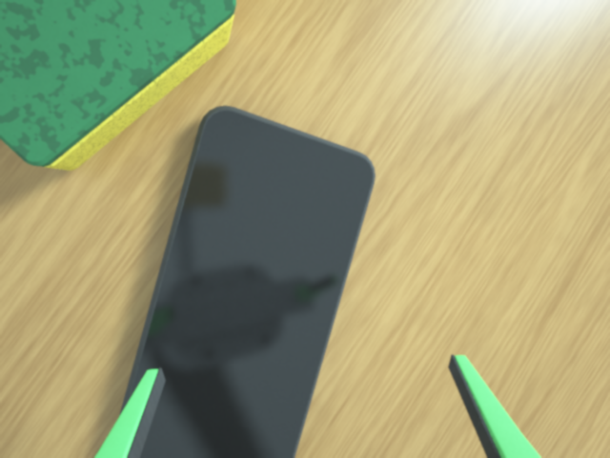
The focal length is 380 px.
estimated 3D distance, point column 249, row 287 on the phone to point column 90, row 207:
6.1 centimetres
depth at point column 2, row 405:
12.9 centimetres
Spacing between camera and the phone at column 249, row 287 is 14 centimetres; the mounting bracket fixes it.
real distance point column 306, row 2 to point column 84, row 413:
17.2 centimetres
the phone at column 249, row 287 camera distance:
14 centimetres
